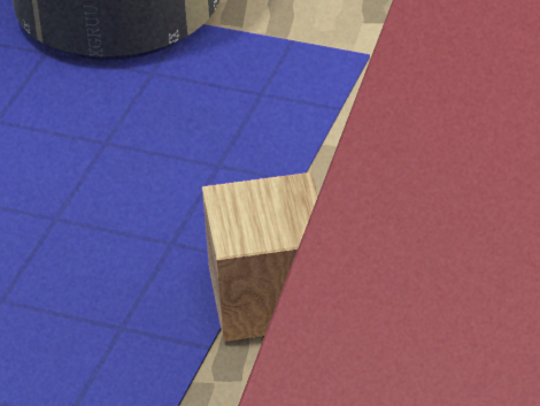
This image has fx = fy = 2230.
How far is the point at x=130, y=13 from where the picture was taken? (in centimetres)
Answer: The distance between the lens and the point at x=130, y=13 is 76.7 centimeters.
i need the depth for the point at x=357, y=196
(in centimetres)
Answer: Relative to the camera, the point at x=357, y=196 sits at a depth of 57.5 centimeters.
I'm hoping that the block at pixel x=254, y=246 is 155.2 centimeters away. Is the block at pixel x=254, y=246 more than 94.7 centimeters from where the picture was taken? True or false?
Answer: false
